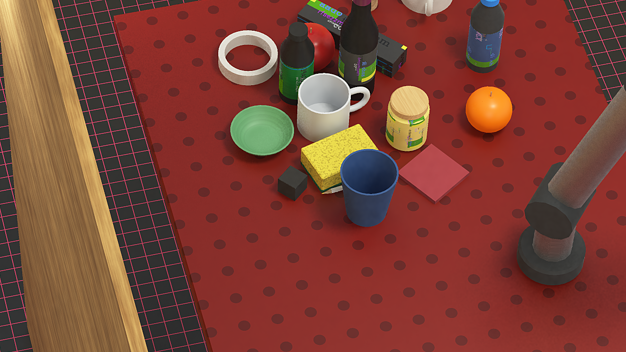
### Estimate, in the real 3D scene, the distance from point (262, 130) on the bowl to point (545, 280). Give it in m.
They're about 0.52 metres apart.

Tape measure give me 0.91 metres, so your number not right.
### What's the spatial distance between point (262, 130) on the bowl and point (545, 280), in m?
According to the information above, 0.91 metres.

